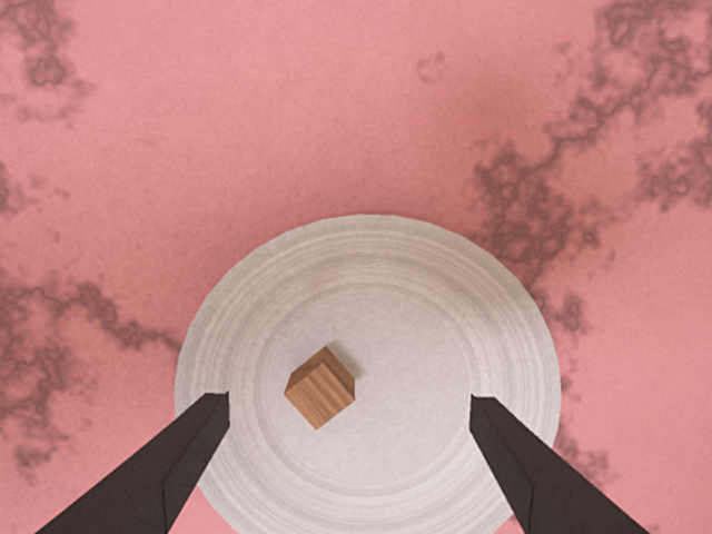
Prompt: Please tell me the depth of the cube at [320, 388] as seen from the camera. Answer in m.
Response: It's 0.211 m away.

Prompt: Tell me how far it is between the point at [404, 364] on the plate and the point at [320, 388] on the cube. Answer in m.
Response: roughly 0.057 m

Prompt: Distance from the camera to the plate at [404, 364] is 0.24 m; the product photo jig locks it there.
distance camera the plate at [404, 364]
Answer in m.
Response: Depth: 0.24 m.

